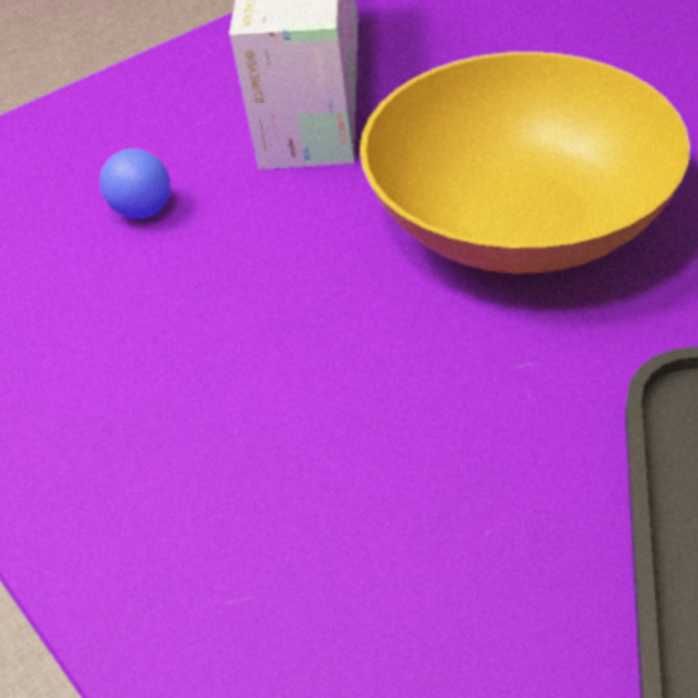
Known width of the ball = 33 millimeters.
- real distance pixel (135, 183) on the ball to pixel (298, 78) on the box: 96 millimeters.
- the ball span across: 33 millimeters.
